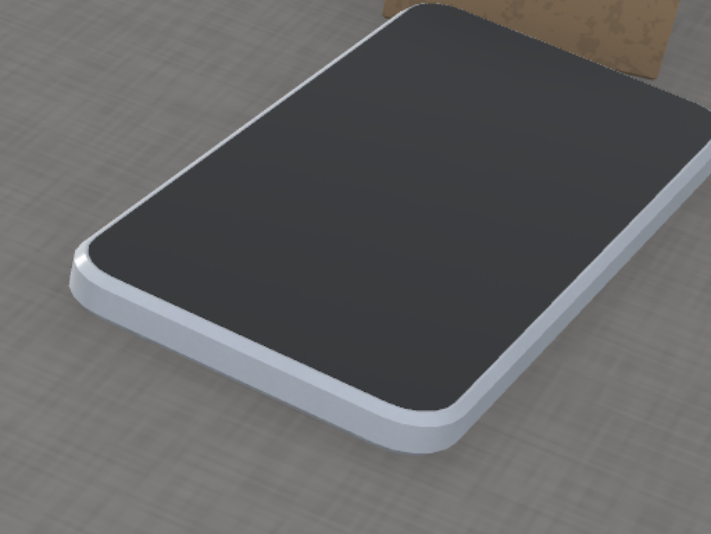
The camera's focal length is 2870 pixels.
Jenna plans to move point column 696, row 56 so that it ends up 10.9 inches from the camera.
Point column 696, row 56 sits 23.7 inches from the camera.
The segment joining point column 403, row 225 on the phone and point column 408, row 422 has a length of 2.3 inches.
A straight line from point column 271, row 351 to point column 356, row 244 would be 1.6 inches long.
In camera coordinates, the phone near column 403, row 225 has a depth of 19.5 inches.
